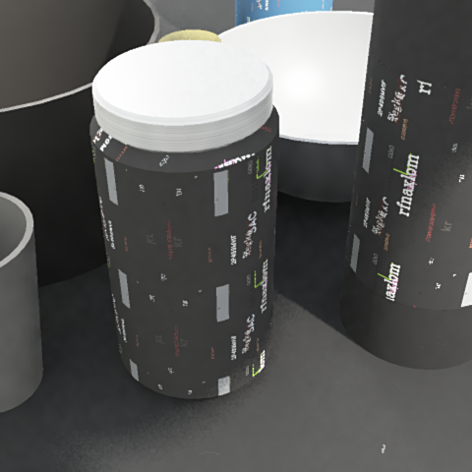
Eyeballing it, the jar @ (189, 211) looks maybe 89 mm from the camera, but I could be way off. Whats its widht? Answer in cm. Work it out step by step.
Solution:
Depth ≈ 31.8 cm
Edges: (101, 219), (275, 219)
Span in pixels = 275 - 101 = 174 px
Focal length ≈ 750 px
True span = depth * span in pixels / focal length = 31.8 * 174 / 750 = 7.4 cm
